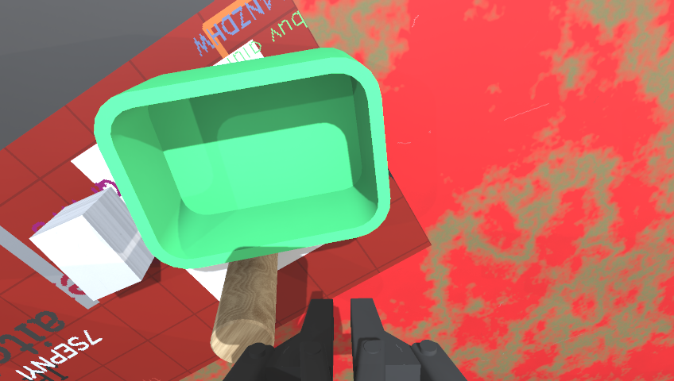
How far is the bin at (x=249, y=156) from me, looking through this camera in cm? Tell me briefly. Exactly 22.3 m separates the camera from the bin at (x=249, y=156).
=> About 22.3 centimetres, going by the photo. Is 22.3 m a typo?
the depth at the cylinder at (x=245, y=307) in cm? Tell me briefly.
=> Its depth is about 17.7 centimetres.
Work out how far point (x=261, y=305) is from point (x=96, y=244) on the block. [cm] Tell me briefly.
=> Around 10.3 centimetres.
